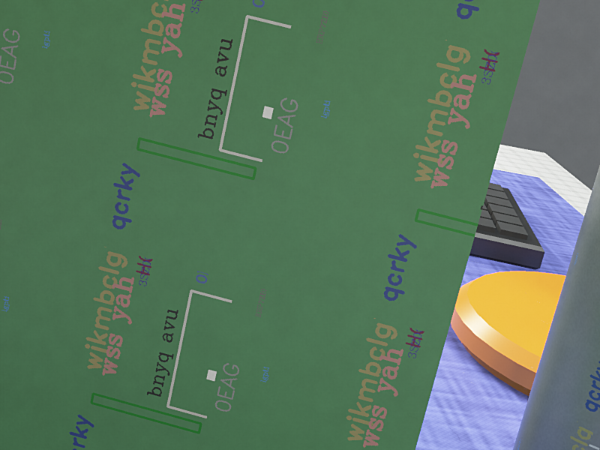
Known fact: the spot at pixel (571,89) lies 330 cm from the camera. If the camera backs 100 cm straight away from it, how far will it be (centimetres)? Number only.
430
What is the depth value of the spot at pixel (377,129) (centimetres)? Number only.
21
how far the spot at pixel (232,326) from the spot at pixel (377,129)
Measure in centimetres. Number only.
5
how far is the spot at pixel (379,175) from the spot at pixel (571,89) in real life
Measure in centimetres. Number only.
321
